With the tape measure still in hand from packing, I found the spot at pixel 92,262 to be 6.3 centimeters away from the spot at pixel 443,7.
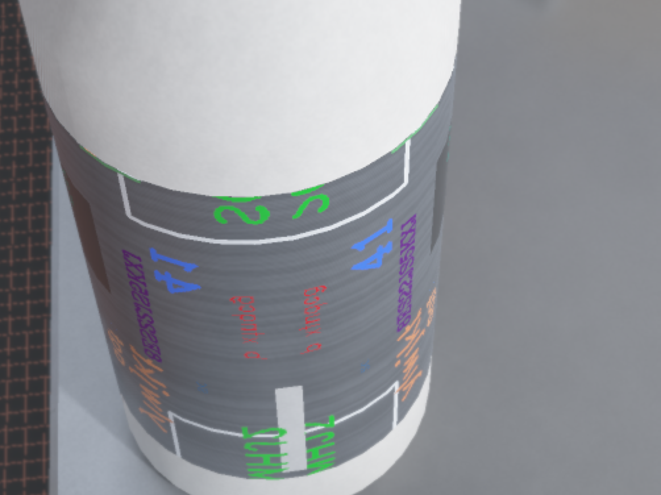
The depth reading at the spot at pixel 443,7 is 15.9 centimeters.
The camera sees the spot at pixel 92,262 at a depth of 19.2 centimeters.
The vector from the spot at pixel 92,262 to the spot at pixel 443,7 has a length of 6.3 centimeters.
